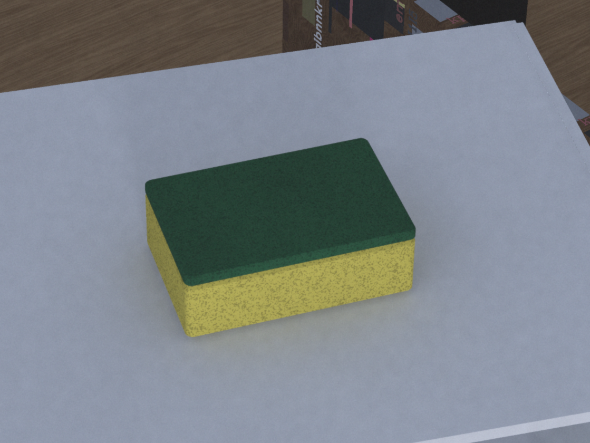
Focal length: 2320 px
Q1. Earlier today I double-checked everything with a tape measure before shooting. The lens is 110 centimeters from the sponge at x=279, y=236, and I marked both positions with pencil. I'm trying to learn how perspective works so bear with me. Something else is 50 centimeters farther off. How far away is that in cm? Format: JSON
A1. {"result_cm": 160}

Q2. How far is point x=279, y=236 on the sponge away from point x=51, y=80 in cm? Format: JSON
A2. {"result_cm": 279}

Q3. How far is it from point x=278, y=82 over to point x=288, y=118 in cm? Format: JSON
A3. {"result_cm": 3.2}

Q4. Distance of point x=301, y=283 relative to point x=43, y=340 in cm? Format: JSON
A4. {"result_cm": 12.6}

